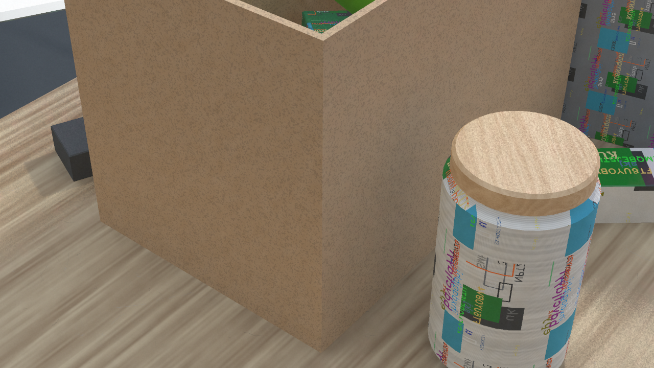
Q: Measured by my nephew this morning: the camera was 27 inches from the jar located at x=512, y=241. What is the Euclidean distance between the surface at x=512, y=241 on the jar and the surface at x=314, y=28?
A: ~13.2 inches
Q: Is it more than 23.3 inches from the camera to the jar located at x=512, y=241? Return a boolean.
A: true
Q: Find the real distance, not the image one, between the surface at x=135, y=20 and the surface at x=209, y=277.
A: ~8.9 inches
